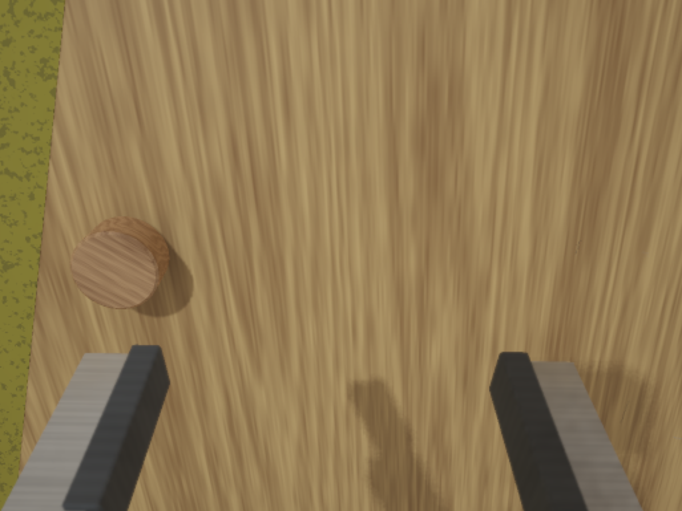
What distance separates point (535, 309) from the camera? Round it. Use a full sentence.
Point (535, 309) is at a depth of 28 cm.
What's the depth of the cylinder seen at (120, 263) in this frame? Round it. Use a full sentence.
The range from the camera to the cylinder seen at (120, 263) is 23 cm.
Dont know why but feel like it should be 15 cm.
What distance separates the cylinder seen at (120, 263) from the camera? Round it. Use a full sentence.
The camera is separated from the cylinder seen at (120, 263) by 23 cm.
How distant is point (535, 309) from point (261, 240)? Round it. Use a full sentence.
The distance from point (261, 240) to point (535, 309) is 15 cm.
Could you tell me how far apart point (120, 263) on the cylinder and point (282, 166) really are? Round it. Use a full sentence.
Between point (120, 263) on the cylinder and point (282, 166), the distance is 8 cm.
